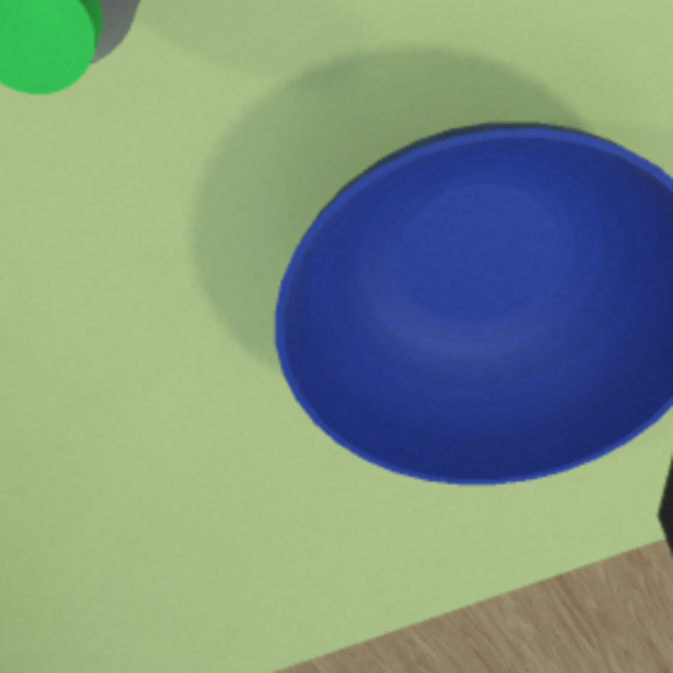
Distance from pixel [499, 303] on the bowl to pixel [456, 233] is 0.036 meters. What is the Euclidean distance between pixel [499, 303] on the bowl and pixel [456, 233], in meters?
0.036 meters
